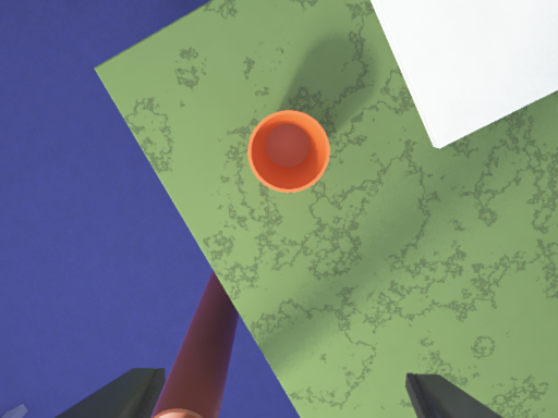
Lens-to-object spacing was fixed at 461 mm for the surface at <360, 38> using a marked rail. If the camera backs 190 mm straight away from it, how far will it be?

That comes to 651 mm.

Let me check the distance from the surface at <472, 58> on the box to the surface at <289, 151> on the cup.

It comes to 216 mm.

